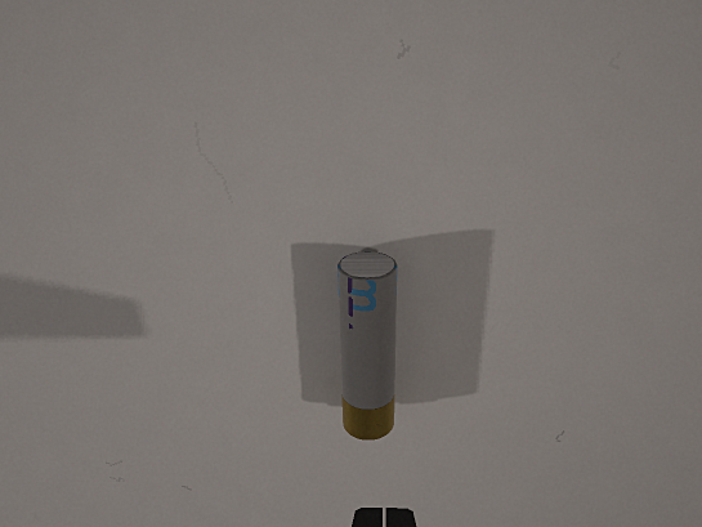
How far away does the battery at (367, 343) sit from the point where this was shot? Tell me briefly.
It's 142 millimetres away.
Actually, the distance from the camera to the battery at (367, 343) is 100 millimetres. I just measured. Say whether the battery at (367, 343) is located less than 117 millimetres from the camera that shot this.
Yes.
